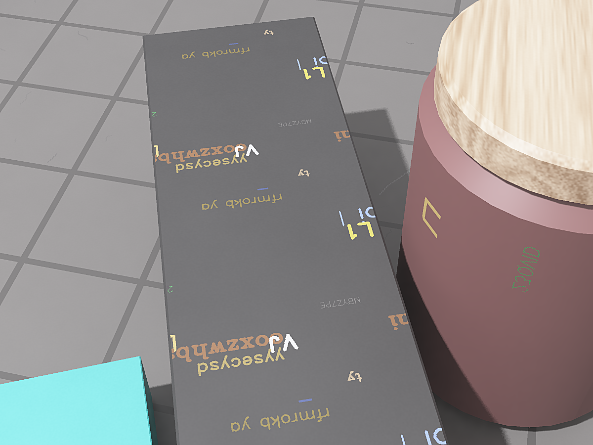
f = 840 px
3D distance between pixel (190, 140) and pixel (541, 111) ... 12.6 centimetres
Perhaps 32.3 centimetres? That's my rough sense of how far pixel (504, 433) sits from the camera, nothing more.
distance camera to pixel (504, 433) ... 29.4 centimetres
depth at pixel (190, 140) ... 29.1 centimetres
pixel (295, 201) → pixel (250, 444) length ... 8.6 centimetres
